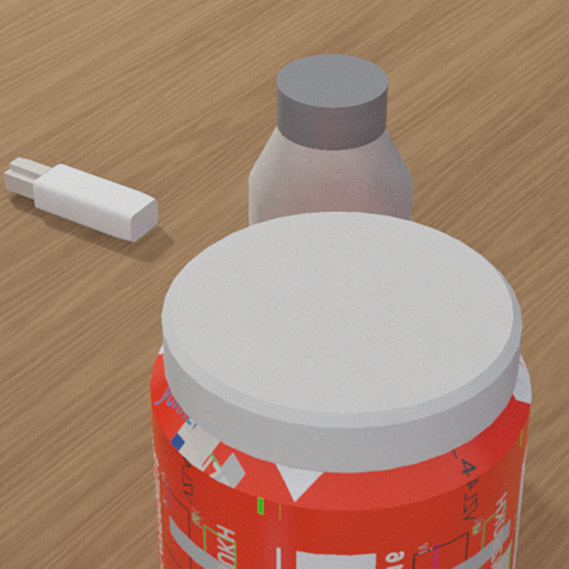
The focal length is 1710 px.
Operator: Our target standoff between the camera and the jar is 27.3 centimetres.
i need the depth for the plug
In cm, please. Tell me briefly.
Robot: That's 58.1 centimetres.
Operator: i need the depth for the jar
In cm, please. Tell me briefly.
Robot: It's 32.8 centimetres away.
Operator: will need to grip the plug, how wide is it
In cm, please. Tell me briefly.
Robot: It measures about 1.7 centimetres.
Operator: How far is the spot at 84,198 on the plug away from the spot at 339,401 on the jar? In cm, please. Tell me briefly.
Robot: 26.8 centimetres or so.
